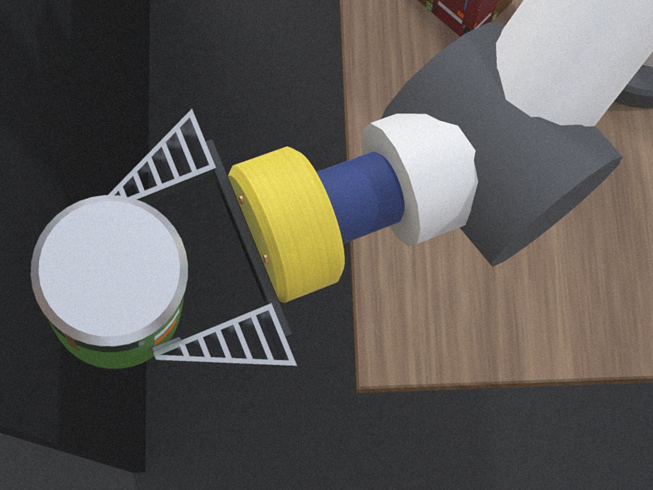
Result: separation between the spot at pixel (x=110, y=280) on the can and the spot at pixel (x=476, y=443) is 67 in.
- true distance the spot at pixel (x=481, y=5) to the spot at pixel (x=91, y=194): 34 in
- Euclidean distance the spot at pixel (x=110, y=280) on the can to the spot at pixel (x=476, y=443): 67 in
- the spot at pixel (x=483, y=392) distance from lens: 90 in
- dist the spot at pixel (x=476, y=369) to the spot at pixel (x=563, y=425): 46 in
